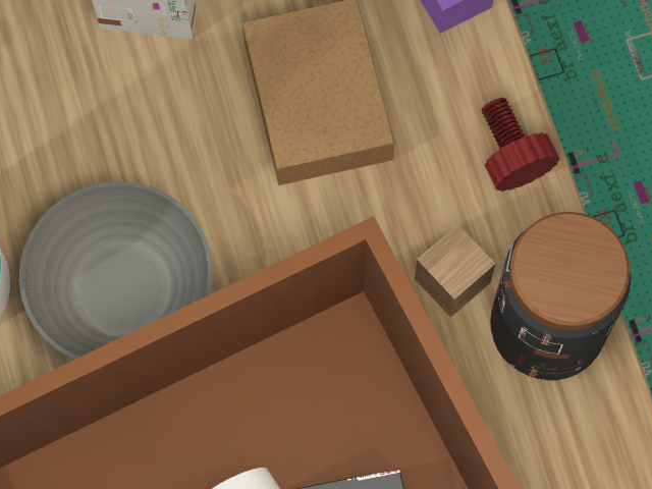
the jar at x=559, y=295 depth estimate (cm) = 117.7
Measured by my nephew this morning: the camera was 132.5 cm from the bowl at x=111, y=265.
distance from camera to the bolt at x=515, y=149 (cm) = 130.2
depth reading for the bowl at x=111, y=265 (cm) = 132.5
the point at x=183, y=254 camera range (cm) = 131.5
